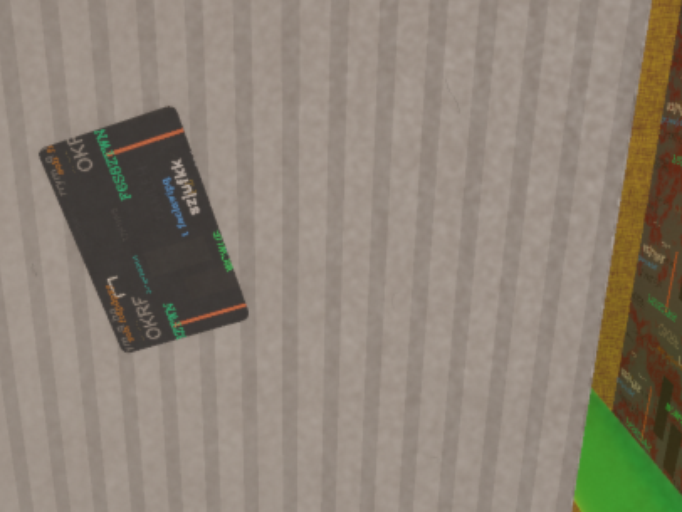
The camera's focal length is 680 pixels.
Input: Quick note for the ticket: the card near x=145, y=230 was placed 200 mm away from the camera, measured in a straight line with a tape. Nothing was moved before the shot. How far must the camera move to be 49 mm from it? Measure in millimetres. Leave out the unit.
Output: 151
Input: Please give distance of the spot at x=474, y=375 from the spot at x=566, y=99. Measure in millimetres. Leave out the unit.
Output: 88
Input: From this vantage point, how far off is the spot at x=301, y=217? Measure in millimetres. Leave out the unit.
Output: 202
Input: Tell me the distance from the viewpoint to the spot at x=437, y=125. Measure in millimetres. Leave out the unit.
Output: 196
